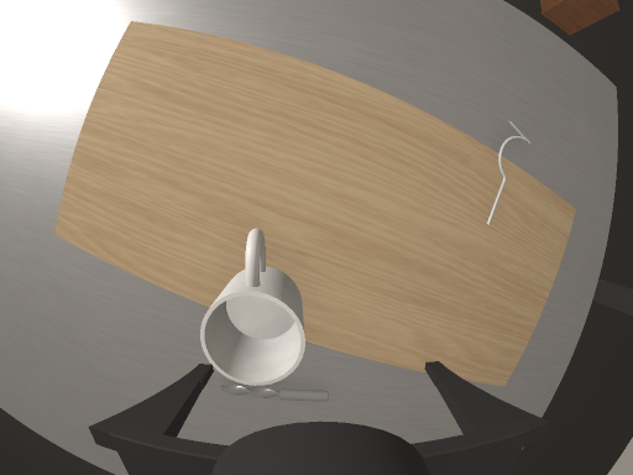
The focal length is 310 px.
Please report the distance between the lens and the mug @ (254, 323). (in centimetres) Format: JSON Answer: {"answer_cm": 26.4}
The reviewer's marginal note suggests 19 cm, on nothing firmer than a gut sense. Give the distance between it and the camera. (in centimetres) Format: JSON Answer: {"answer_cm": 26.4}
